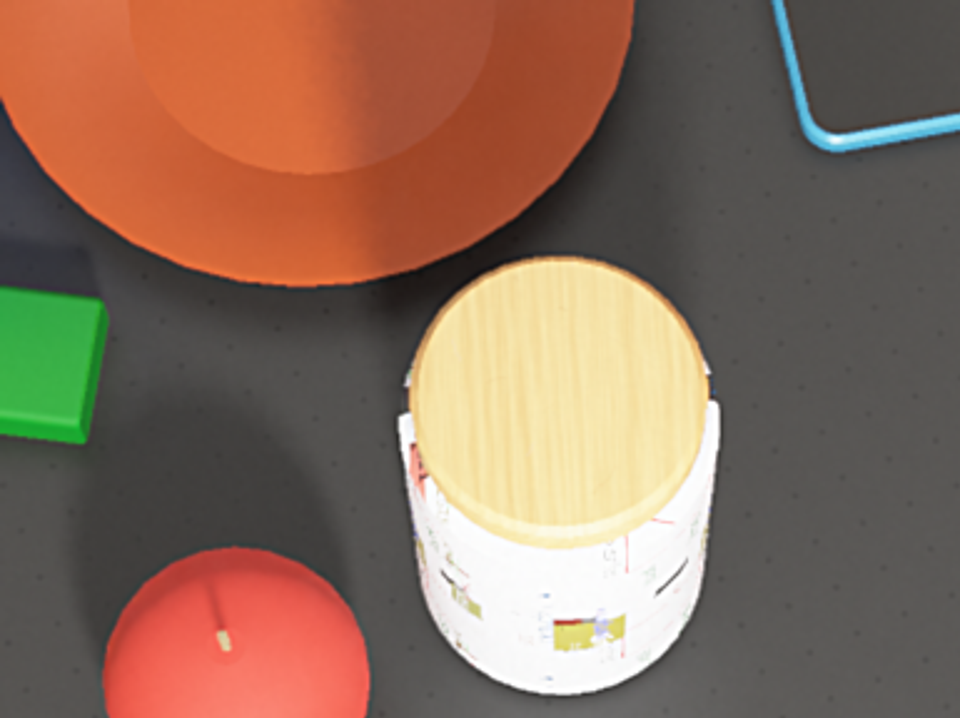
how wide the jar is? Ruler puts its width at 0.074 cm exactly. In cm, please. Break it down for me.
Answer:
0.074 cm can't be right, so I'll go by the picture.
Depth ≈ 89.4 cm
Endpoints: (407, 474), (711, 474)
Apparent size = 711 - 407 = 304 px
Focal length ≈ 3690 px
True size = depth × apparent size / focal length = 89.4 × 304 / 3690 = 7.4 cm
